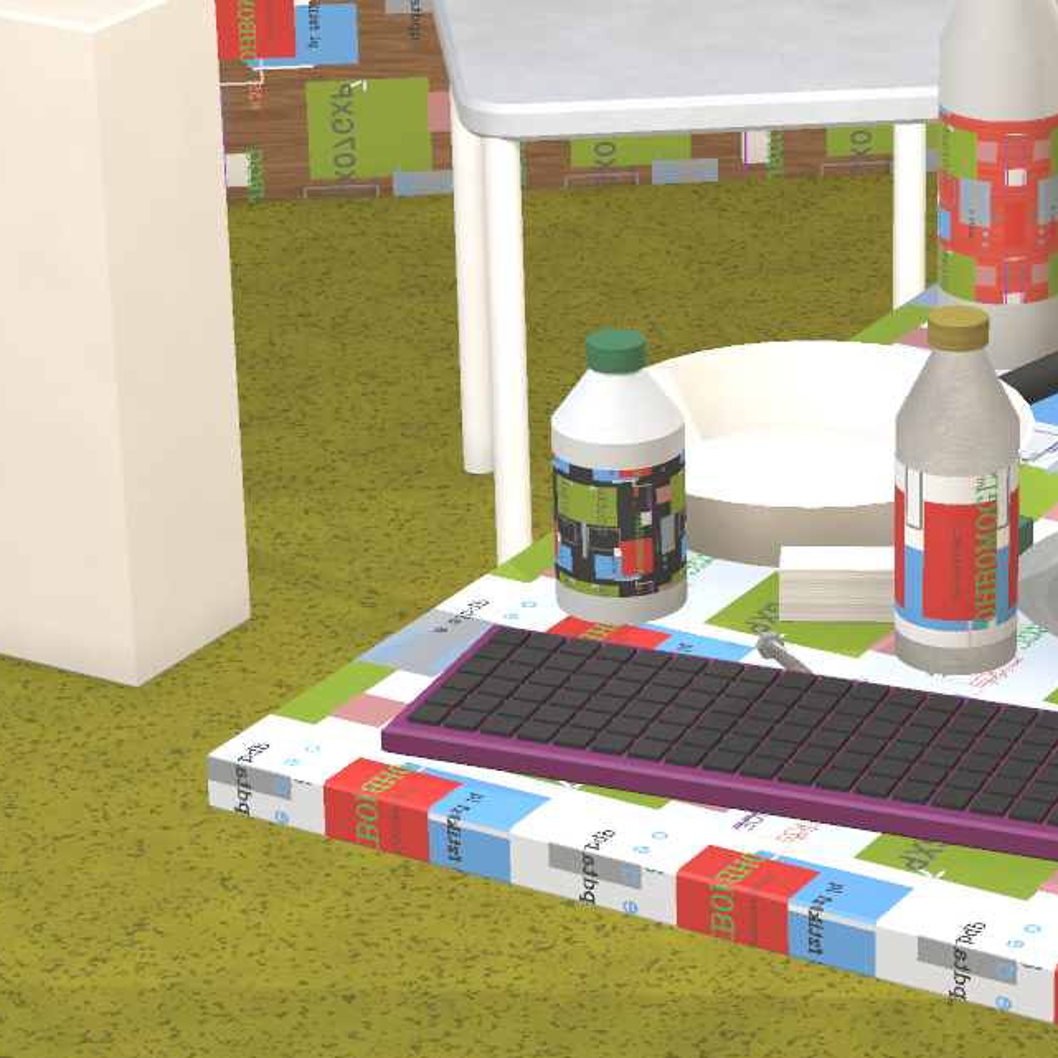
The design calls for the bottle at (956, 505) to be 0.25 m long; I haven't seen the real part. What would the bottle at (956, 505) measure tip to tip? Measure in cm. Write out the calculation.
Distance from the camera ≈ 237.1 cm
Opposite edges: (957, 306), (957, 674)
Span in pixels = 674 - 306 = 368 px
Focal length ≈ 4810 px
Actual span = distance from the camera * span in pixels / focal length = 237.1 * 368 / 4810 = 18.1 cm
